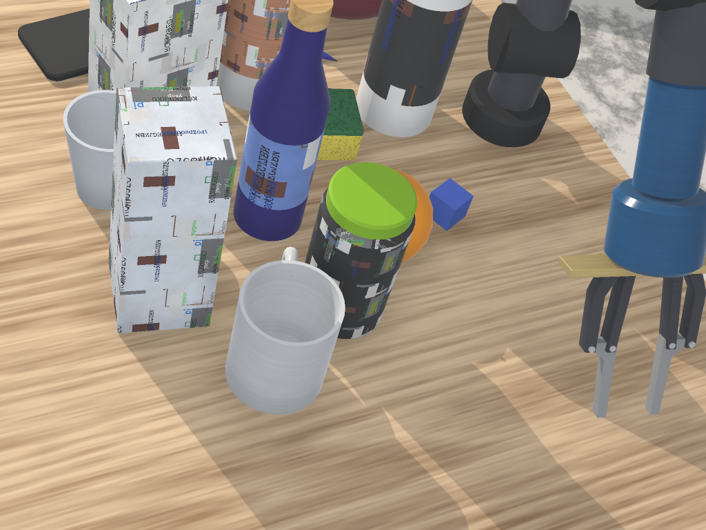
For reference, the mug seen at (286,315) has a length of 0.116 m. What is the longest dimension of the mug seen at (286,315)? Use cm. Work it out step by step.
Real size: about 11.6 cm (as stated)
There's nothing to calculate: the length is 11.6 cm.
